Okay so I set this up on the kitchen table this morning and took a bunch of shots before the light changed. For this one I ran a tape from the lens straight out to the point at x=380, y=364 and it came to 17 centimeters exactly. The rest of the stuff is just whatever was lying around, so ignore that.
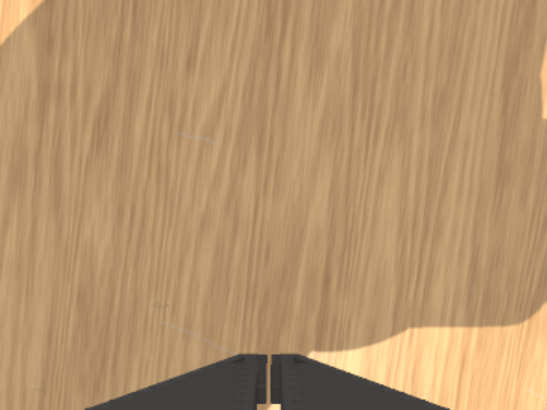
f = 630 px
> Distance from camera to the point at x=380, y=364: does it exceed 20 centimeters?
Nope
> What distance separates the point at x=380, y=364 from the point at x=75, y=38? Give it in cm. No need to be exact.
Roughly 12 centimeters
